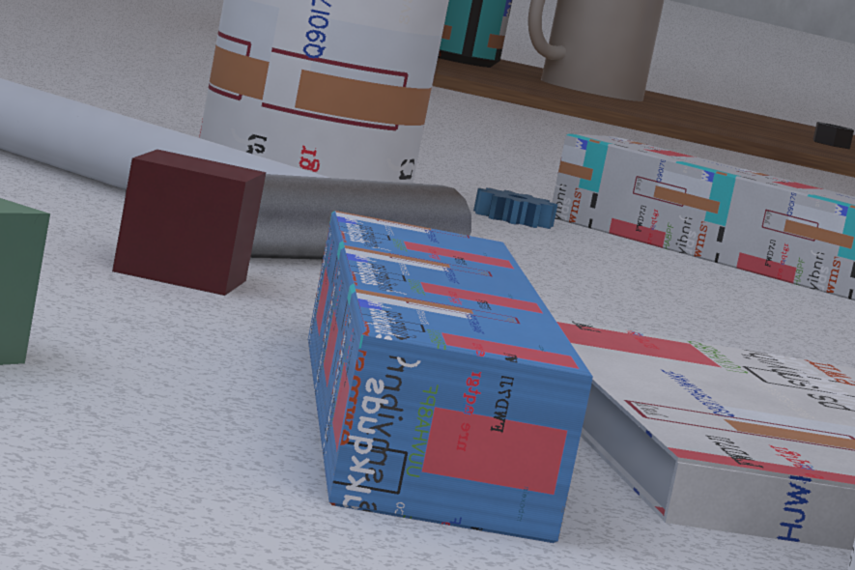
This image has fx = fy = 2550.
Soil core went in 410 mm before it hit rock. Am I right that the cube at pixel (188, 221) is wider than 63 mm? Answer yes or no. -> no
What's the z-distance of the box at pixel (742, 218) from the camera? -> The scene depth at the box at pixel (742, 218) is 1043 mm.
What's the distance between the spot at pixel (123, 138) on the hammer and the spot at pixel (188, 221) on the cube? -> Between the spot at pixel (123, 138) on the hammer and the spot at pixel (188, 221) on the cube, the distance is 170 mm.
